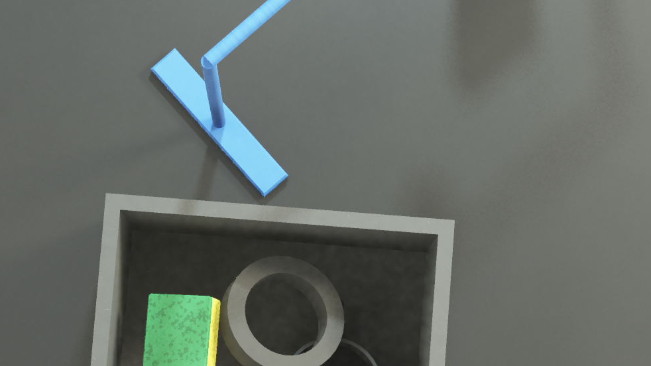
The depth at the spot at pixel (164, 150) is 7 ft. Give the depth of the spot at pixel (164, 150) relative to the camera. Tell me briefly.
According to the information above, 7 ft.
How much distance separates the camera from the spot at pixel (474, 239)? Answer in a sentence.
The camera is 7 ft from the spot at pixel (474, 239).
